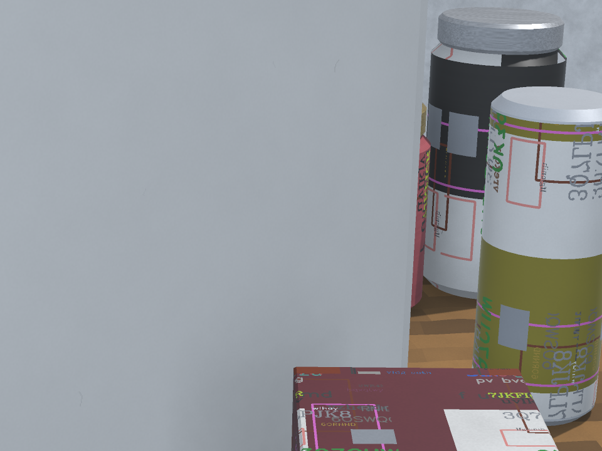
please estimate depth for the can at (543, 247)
51.1 cm

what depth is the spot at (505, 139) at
51 cm

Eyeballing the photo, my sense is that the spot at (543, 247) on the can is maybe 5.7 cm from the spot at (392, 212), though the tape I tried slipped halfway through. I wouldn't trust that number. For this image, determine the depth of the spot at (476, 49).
64 cm

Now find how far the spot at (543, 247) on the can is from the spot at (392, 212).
9.1 cm

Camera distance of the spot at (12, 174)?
34.8 cm

